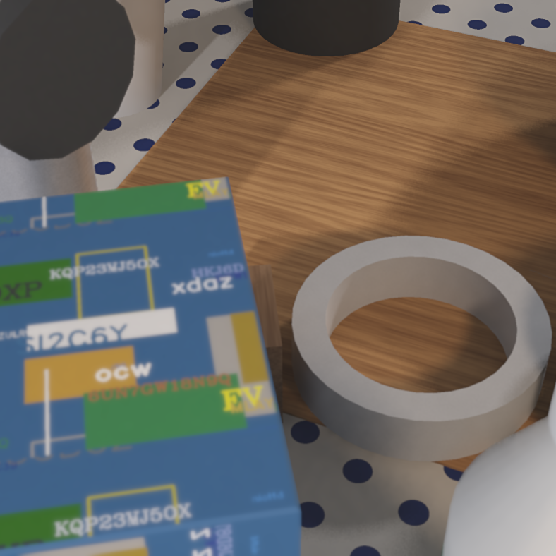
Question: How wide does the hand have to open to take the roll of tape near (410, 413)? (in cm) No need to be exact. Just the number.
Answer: 10

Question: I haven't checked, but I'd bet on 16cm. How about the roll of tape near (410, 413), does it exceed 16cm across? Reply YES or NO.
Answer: NO

